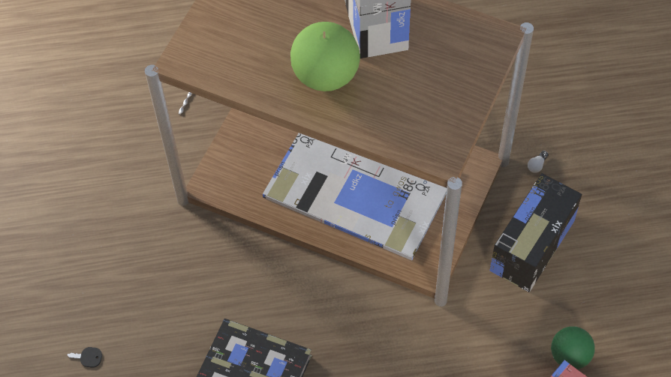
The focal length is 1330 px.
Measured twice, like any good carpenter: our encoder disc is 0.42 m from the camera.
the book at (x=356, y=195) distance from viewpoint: 1.85 m
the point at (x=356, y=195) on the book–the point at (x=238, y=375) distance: 0.31 m
